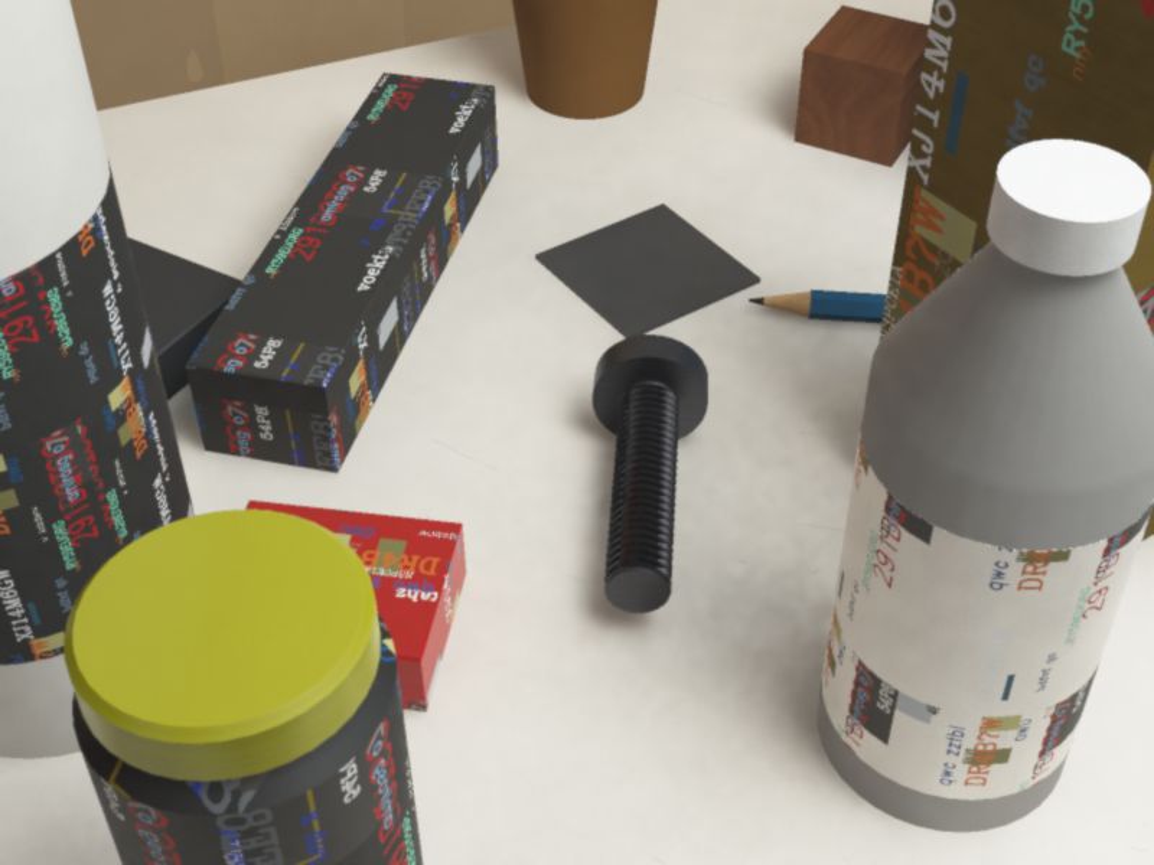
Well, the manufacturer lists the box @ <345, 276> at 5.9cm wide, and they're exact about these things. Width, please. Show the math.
Real size: about 5.9 cm (given)
Answer: 5.9 cm
